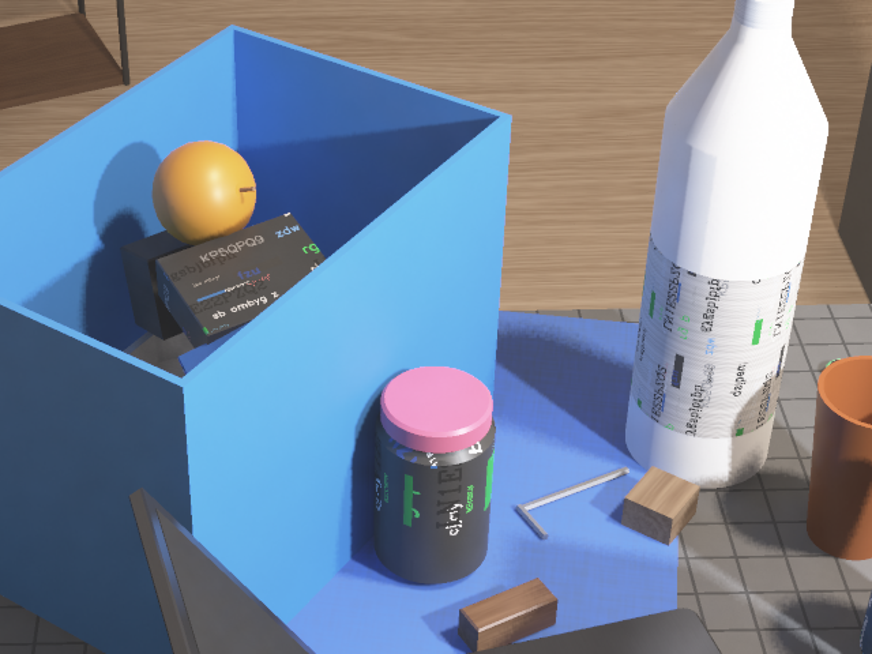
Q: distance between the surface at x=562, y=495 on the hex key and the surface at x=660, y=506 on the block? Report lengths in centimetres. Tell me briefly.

They're about 6.3 centimeters apart.

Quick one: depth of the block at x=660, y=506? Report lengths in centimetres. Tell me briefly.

104.4 centimeters.

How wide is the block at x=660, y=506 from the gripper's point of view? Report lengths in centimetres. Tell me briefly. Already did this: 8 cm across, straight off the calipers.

8 centimeters wide.

